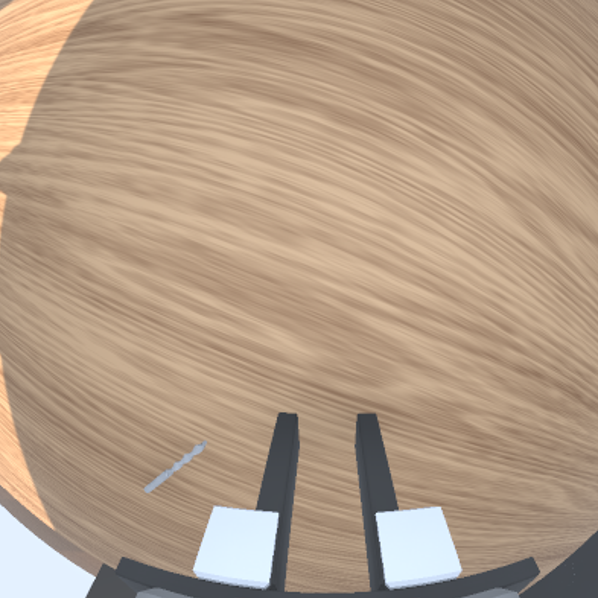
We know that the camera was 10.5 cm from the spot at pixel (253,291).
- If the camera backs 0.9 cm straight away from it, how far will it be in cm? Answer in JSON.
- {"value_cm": 11.4}
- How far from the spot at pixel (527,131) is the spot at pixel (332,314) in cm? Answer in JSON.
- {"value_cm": 11}
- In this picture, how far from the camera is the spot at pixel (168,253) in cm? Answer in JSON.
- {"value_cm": 10.5}
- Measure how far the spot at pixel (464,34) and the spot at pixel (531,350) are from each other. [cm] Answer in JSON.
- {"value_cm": 14}
